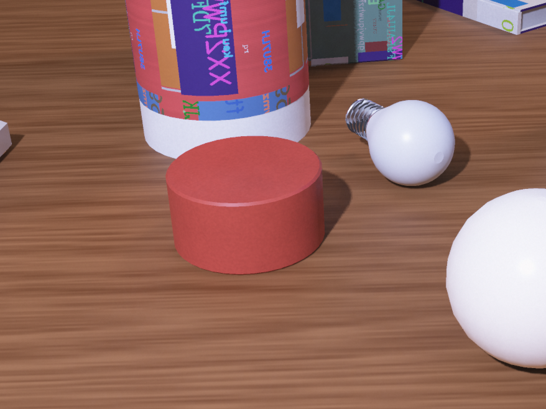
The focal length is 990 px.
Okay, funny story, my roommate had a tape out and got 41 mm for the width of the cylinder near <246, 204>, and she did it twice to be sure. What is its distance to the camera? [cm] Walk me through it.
Physical size ≈ 4.1 cm (as stated)
Endpoints: (170, 209), (323, 201)
Apparent size = √((323 - 170)² + (209 - 201)²) = 153 px
Distance from the camera = focal length · physical size / apparent size = 990 · 4.1 / 153 = 26.5 cm
